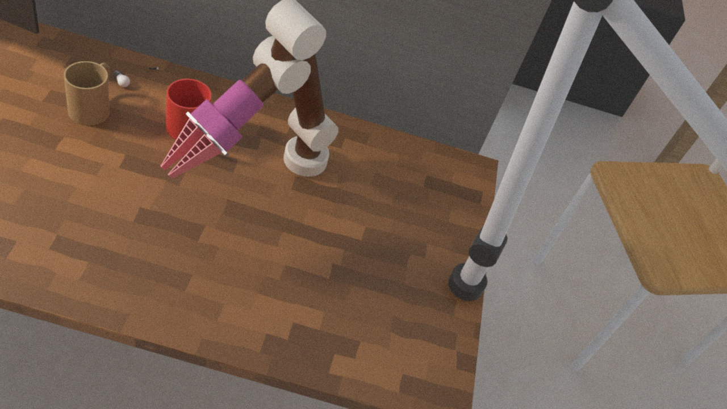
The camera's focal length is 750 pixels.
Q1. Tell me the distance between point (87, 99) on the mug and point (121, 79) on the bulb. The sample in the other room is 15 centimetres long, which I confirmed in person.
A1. Approximately 13.8 centimetres.

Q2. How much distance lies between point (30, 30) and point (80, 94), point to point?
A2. Around 18.3 centimetres.

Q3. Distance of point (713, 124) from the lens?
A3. Its depth is about 97.4 centimetres.

